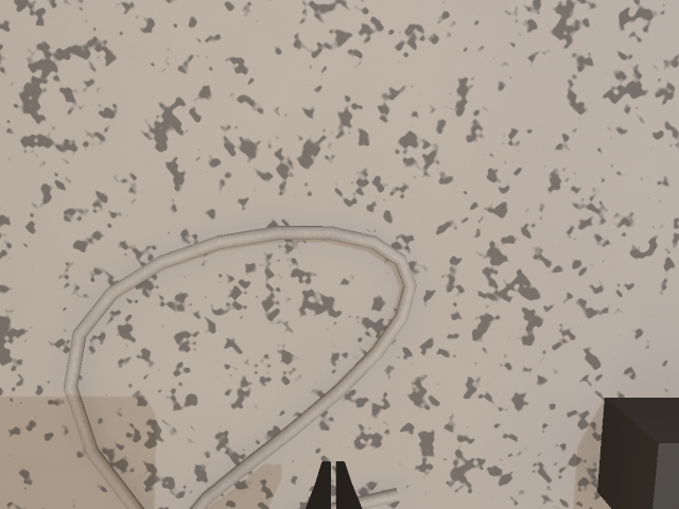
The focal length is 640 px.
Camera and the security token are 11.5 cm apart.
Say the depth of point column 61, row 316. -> approx. 18.6 cm
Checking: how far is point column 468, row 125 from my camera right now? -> approx. 18.3 cm
